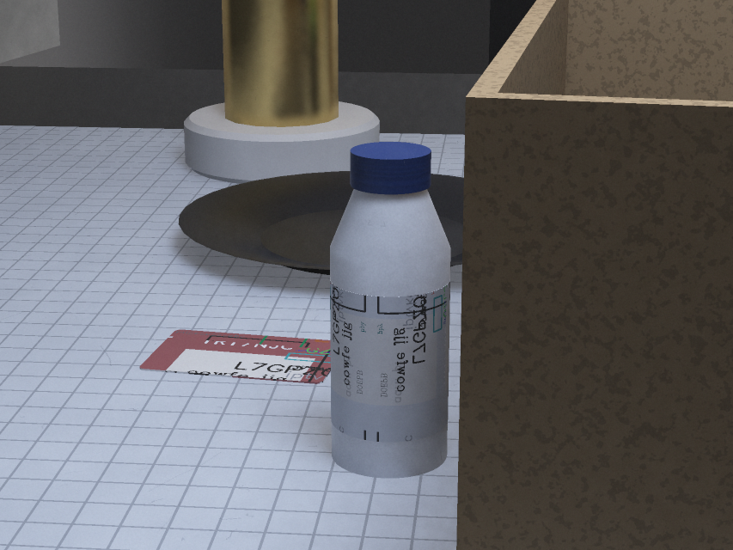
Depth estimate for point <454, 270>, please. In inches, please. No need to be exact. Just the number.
32
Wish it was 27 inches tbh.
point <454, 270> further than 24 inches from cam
Yes.
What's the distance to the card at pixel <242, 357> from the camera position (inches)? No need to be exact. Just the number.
27
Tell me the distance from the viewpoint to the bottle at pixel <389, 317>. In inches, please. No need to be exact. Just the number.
21
